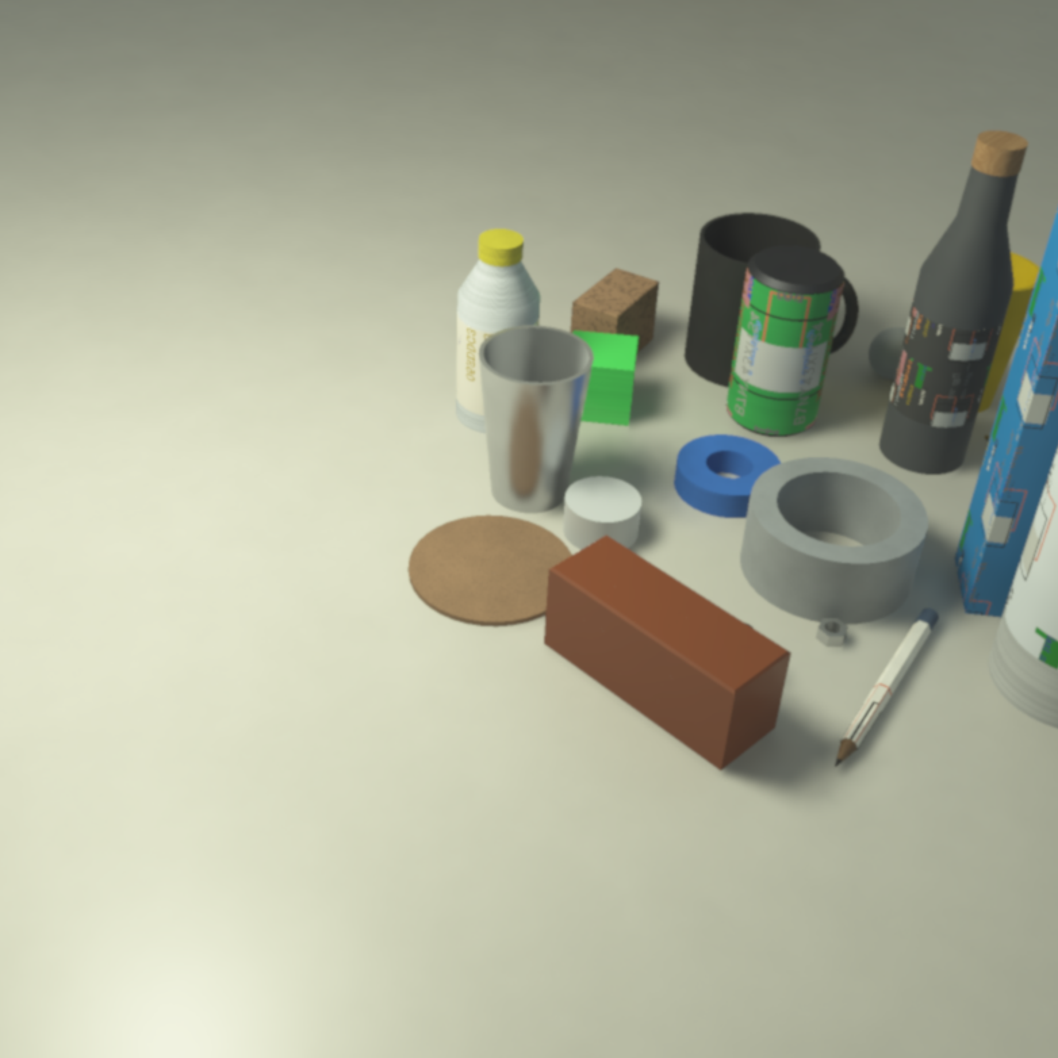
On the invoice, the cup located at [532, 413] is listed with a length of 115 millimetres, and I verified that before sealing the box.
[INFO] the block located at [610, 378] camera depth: 957 millimetres
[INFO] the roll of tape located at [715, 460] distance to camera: 931 millimetres
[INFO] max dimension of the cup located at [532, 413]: 115 millimetres
